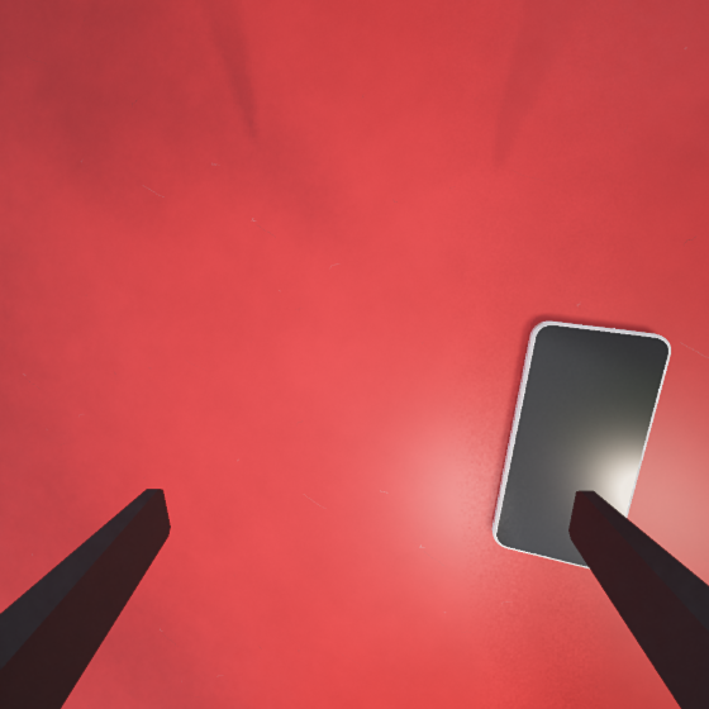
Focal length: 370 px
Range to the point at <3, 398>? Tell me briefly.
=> Approximately 34.9 cm.
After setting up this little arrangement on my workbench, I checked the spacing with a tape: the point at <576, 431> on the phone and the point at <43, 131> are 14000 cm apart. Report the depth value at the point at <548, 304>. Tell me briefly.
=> It's roughly 22.9 cm from the lens.
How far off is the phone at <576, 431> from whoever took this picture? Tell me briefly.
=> I'd say 22.8 cm.
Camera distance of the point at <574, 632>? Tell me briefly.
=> That's 25.4 cm.
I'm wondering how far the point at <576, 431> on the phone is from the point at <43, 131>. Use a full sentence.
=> About 45.1 cm, going by the photo. Is 14000 cm a typo?
